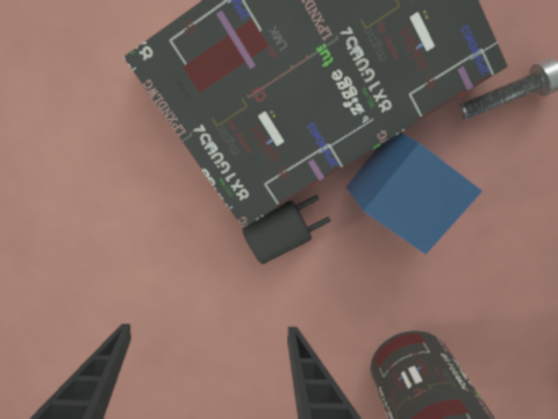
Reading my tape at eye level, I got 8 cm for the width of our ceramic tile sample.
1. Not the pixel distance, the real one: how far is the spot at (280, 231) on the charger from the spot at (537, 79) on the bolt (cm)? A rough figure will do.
around 20 cm
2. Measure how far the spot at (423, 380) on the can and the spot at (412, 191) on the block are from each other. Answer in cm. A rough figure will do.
around 14 cm
